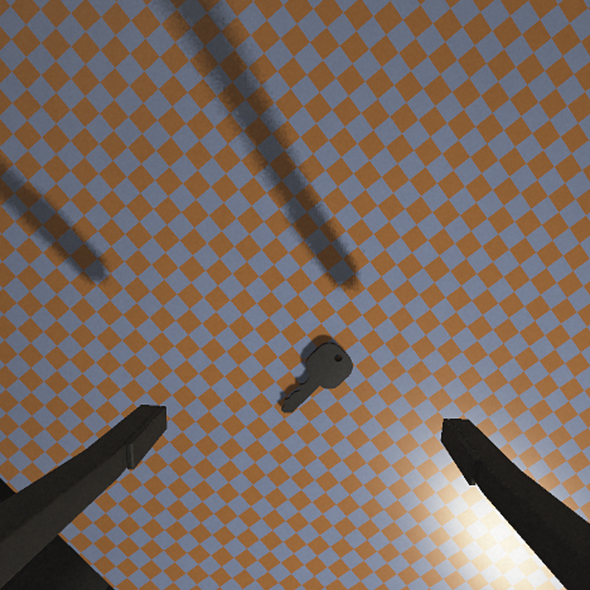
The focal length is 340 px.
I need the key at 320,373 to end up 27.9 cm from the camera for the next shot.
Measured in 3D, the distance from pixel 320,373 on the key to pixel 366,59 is 15.1 cm.
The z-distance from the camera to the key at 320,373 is 17.5 cm.
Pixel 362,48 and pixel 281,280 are 11.3 cm apart.
